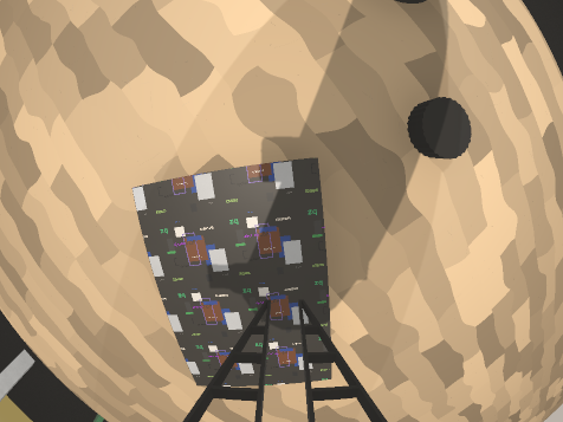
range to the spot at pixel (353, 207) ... 22.2 cm
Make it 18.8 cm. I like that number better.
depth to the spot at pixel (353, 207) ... 22.2 cm
